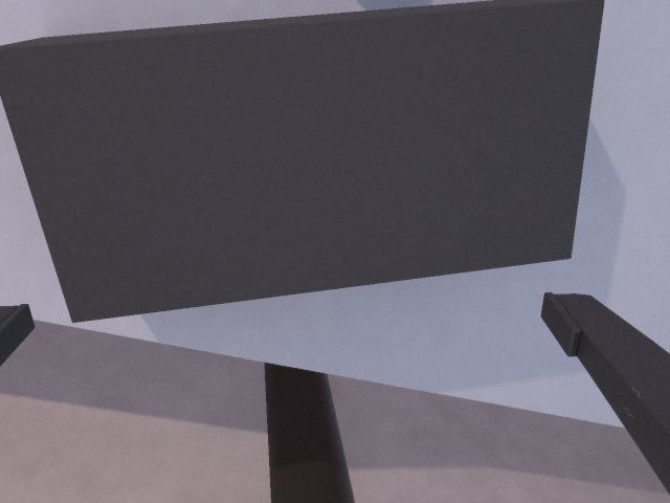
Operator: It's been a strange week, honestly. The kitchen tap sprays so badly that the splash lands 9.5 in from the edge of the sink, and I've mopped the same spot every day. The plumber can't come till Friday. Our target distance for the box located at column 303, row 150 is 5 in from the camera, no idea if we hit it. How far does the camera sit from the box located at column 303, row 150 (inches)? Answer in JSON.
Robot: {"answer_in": 9}
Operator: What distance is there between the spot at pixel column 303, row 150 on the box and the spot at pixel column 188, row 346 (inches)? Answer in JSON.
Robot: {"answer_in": 7}
